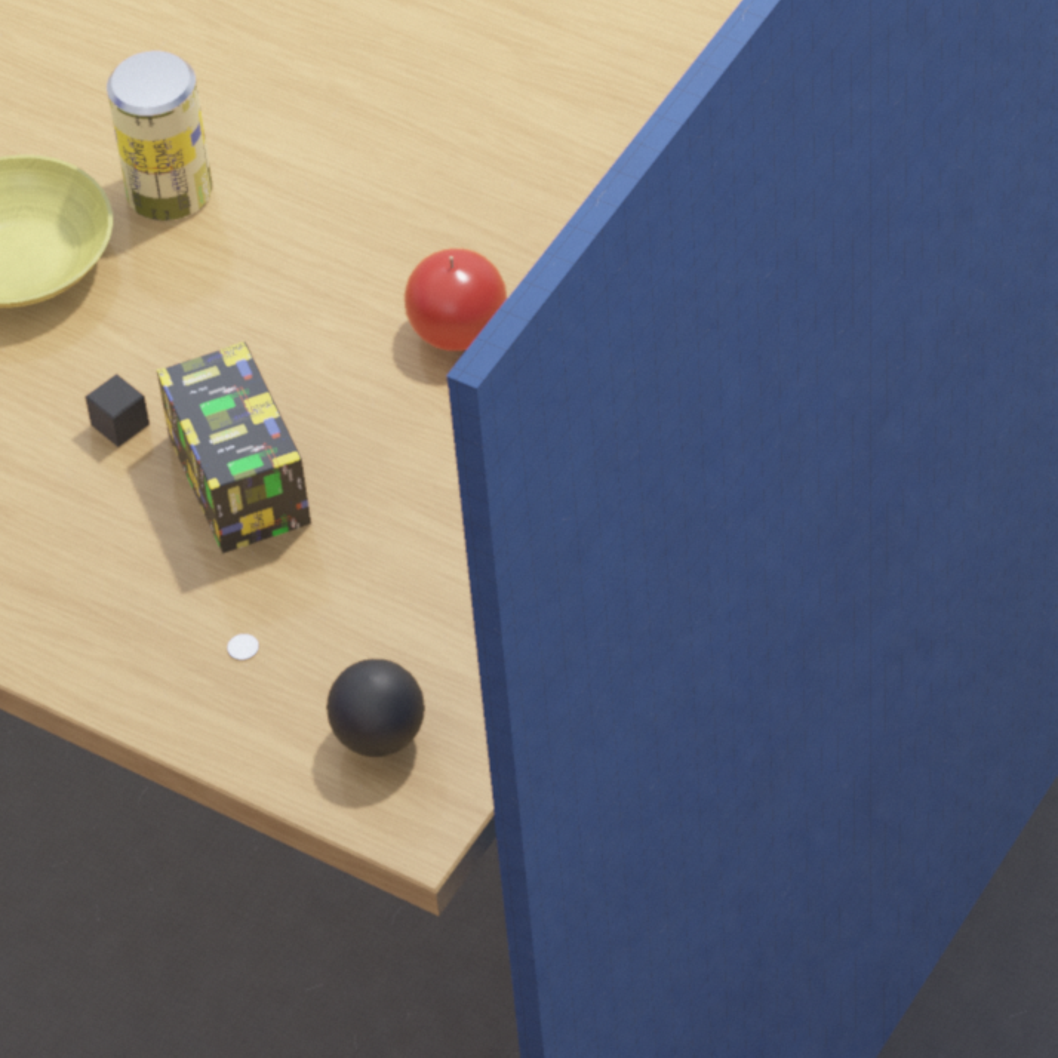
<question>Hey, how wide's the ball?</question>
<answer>Roughly 0.07m</answer>
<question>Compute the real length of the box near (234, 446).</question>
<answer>Roughly 0.14m</answer>
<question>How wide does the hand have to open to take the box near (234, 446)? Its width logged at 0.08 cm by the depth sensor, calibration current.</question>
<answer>I think there's been a mix-up: it looks like 0.08m, not 0.08 cm.</answer>
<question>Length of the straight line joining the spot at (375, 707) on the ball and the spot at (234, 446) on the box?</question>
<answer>Roughly 0.25m</answer>
